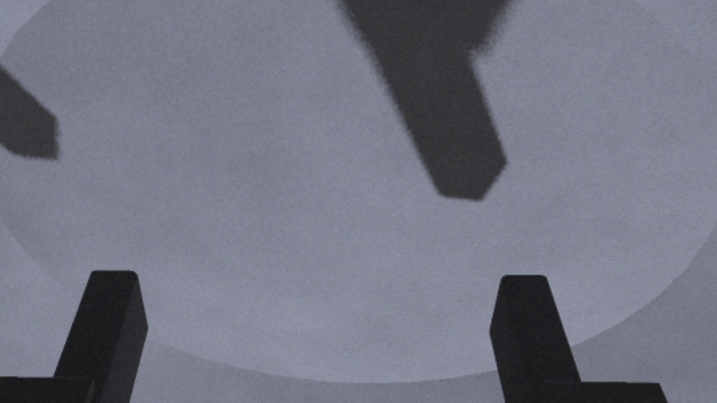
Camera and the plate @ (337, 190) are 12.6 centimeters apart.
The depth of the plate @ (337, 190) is 12.6 centimeters.
